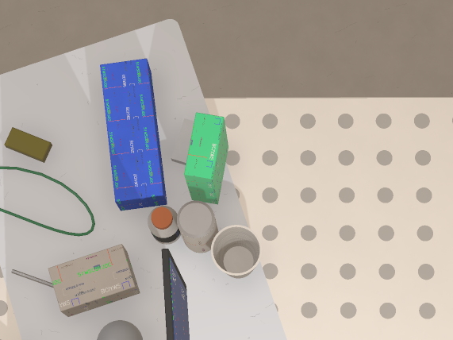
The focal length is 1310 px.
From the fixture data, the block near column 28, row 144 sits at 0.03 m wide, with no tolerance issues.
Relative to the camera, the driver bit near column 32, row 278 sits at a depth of 1.86 m.
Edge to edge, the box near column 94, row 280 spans 0.08 m.
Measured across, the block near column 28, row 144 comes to 0.03 m.
